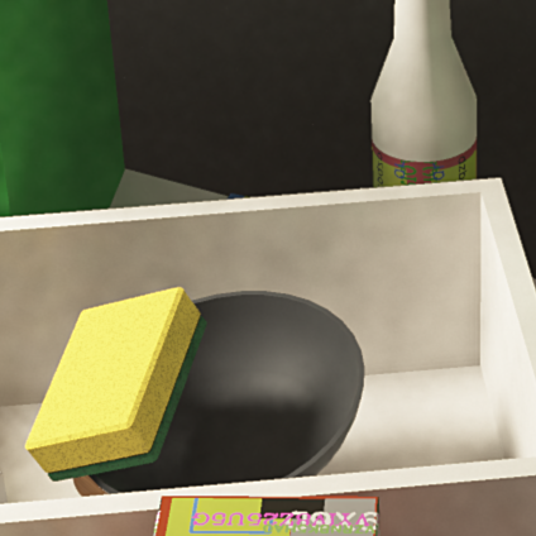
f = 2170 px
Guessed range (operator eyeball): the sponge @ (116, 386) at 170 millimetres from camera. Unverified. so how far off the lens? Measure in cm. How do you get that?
Physical size ≈ 10.4 cm
Endpoints: (81, 475), (159, 292)
Size in pixels = sqrt((159 - 81)^2 + (475 - 292)^2) = 199 px
Depth = focal length * physical size / size in pixels = 2170 * 10.4 / 199 = 113.4 cm
